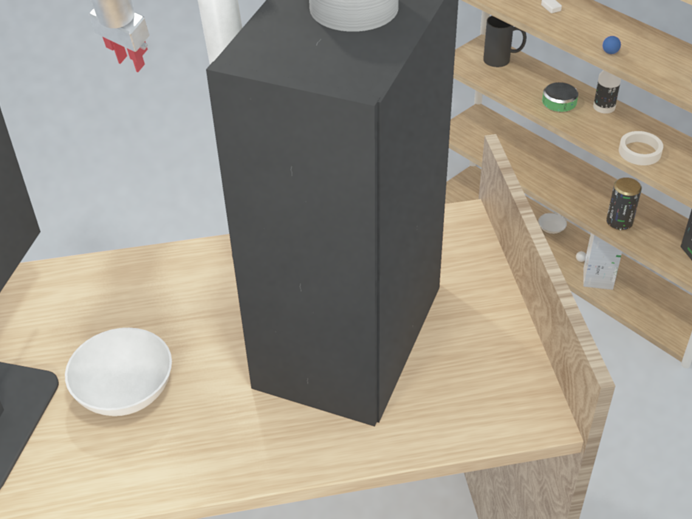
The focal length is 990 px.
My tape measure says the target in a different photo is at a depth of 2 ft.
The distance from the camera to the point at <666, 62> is 7 ft.
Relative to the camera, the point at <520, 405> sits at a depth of 5 ft.
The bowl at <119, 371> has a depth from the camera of 5 ft.
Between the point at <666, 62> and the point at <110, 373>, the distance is 5 ft.
